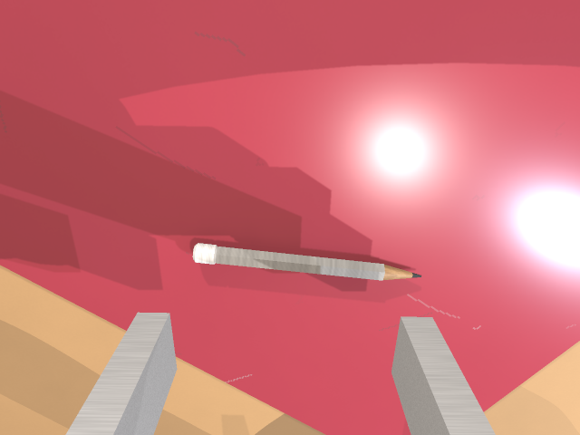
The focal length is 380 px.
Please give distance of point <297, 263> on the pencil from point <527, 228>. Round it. 9 centimeters
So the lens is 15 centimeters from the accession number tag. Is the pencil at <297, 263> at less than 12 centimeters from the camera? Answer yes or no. no
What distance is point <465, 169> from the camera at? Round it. 14 centimeters
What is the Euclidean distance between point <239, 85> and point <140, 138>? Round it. 4 centimeters
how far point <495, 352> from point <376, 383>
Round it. 5 centimeters
